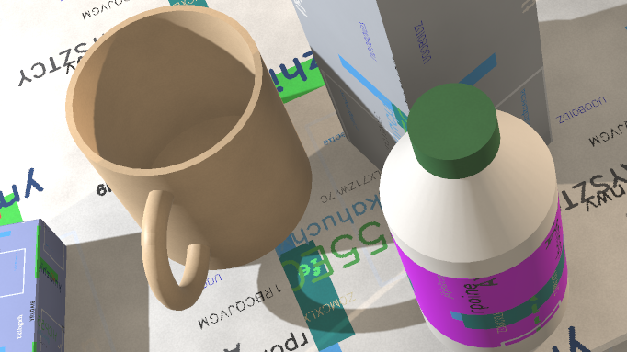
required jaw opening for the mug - 8 cm
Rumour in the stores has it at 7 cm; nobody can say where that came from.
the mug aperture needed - 8 cm
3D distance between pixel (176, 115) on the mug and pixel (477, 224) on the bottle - 21 cm
